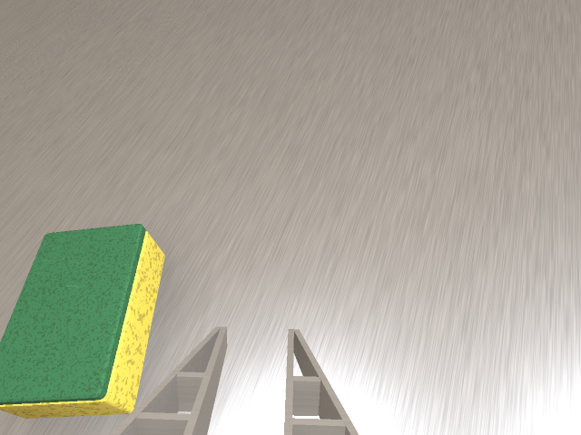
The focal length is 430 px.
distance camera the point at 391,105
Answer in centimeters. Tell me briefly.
Looks like 30.3 cm.
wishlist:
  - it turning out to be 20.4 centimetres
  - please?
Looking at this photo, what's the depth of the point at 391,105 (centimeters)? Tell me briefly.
Looks like 30.3 cm.
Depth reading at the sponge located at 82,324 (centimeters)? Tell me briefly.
About 19.8 cm from the camera.
